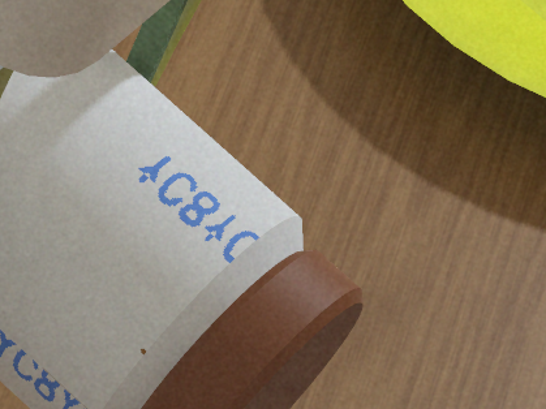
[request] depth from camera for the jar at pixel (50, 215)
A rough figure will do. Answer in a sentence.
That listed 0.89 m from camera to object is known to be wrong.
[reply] The depth is 0.67 m.
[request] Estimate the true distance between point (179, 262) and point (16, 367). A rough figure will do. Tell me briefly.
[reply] Straight line: 0.04 m.
